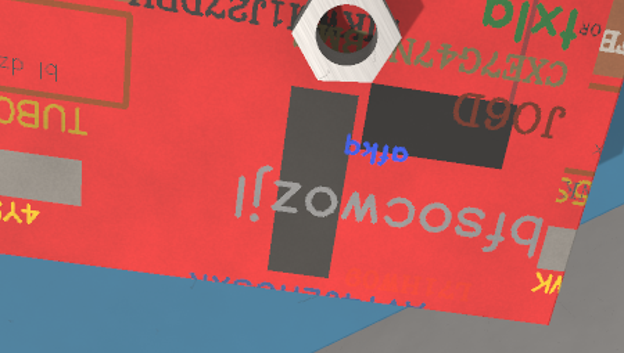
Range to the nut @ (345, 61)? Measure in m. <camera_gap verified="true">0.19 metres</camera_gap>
It's 0.19 metres, as stated.
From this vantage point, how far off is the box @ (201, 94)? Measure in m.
0.203 metres.
